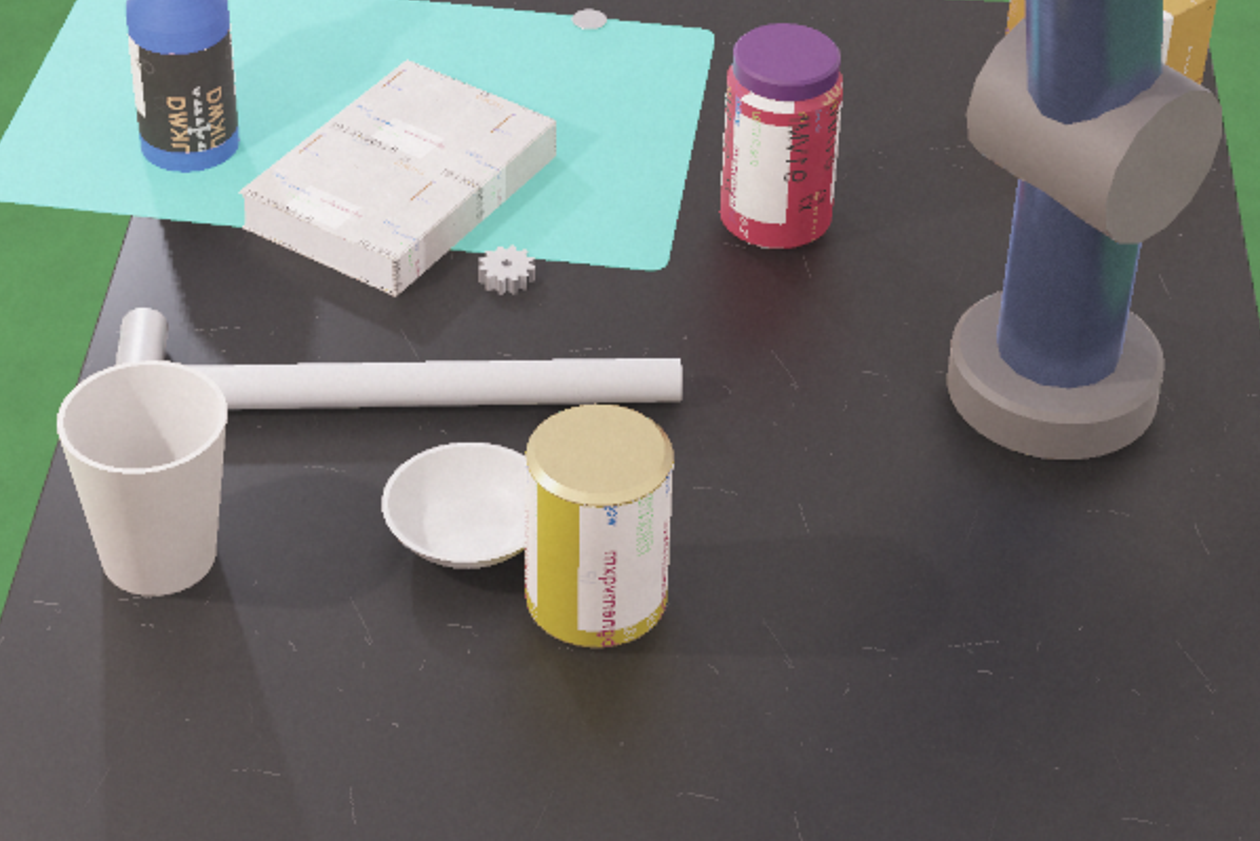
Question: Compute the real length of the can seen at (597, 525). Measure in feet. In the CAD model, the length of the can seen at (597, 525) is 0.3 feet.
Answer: 0.3

